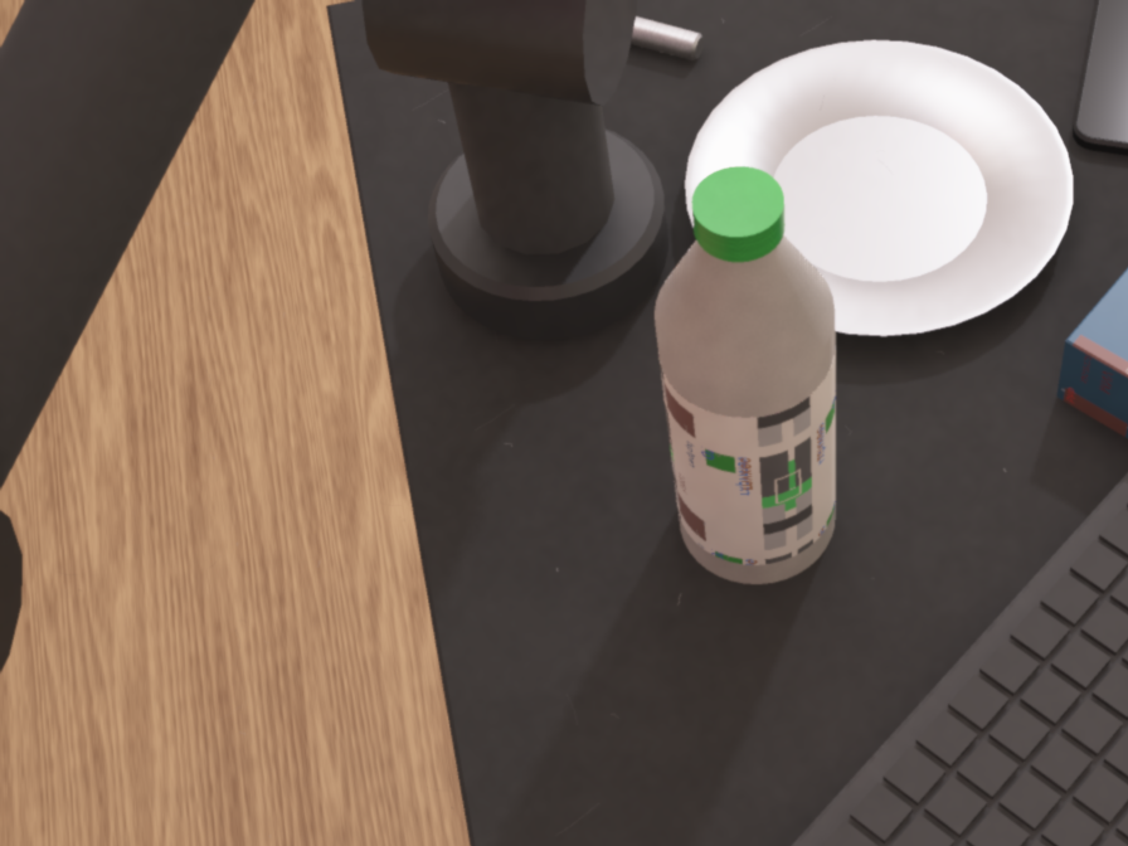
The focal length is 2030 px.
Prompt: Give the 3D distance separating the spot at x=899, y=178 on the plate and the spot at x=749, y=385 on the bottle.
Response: 25.1 cm

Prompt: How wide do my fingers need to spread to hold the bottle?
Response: 6 cm

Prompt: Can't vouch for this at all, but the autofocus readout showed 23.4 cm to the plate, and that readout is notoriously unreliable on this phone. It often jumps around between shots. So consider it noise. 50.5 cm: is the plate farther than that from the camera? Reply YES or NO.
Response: YES

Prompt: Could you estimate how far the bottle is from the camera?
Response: 68.6 cm

